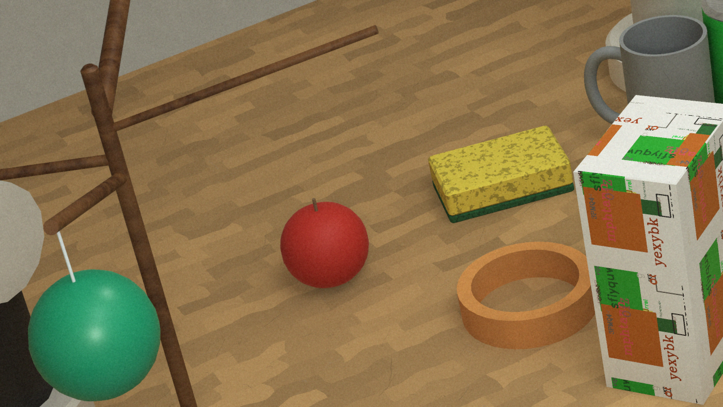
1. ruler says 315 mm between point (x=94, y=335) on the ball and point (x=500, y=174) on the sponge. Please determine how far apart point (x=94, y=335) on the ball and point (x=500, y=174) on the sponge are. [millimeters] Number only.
315
